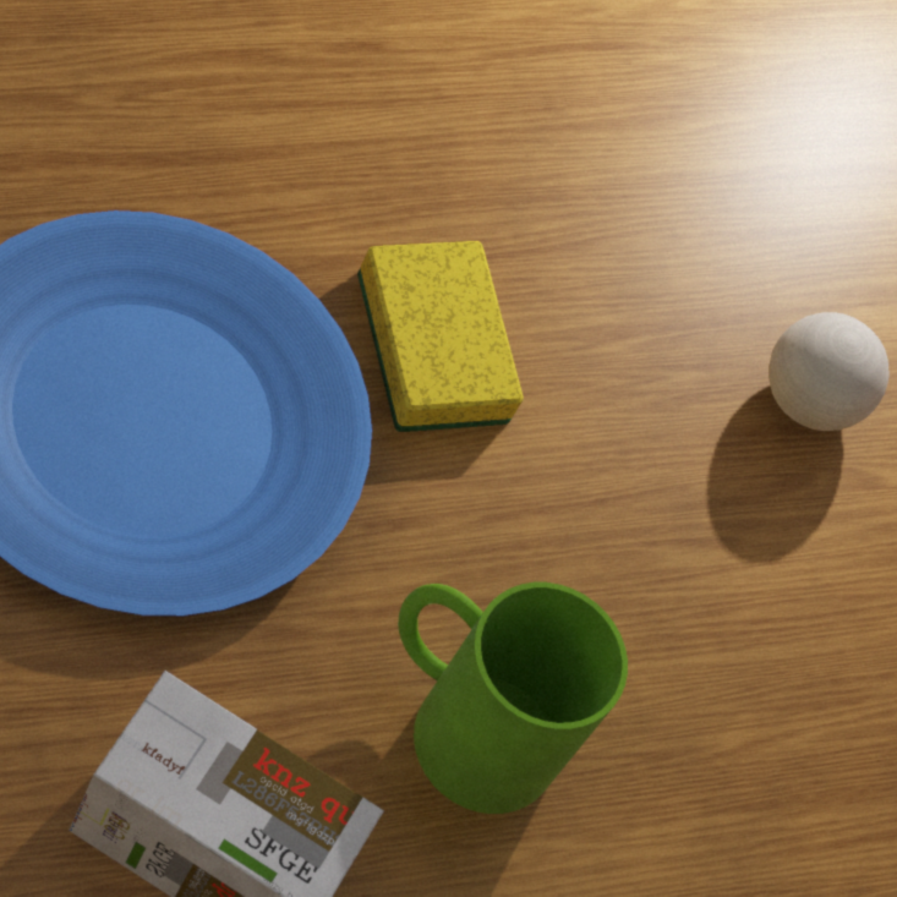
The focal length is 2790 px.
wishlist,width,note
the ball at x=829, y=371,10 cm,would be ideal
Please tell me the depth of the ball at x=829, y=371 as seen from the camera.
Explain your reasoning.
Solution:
True size ≈ 6.5 cm
Edge pixels: (769, 371), (887, 371)
Apparent size = 887 − 769 = 118 px
Depth = focal length × true size ÷ apparent size = 2790 × 6.5 ÷ 118 = 153.7 cm
